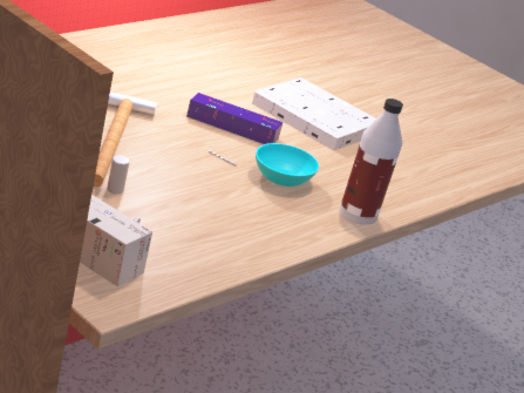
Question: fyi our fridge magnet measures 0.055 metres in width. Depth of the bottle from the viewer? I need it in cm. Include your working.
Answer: Actual span ≈ 6.7 cm
Edge pixels: (357, 155), (394, 167)
Apparent span = √((394 - 357)² + (167 - 155)²) = 39 px
Focal length ≈ 1200 px
Depth = focal length × actual span / apparent span = 1200 × 6.7 / 39 = 206.2 cm
